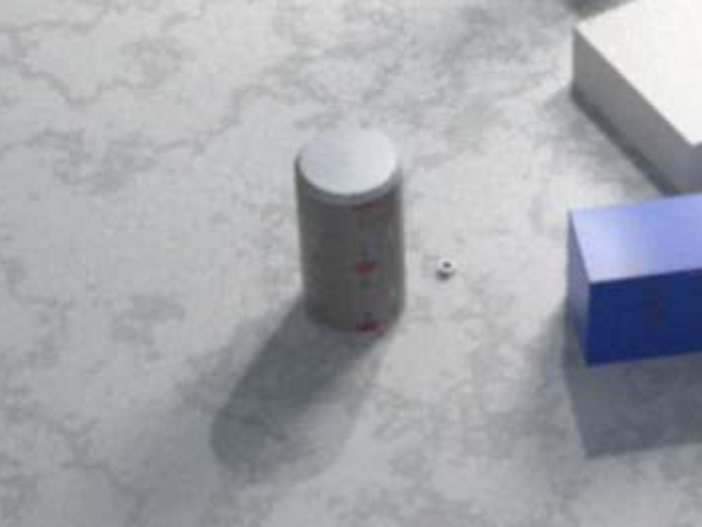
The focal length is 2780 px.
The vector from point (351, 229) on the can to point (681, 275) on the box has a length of 0.2 meters.
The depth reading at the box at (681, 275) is 1.66 meters.
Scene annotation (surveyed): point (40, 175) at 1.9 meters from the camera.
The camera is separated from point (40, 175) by 1.9 meters.
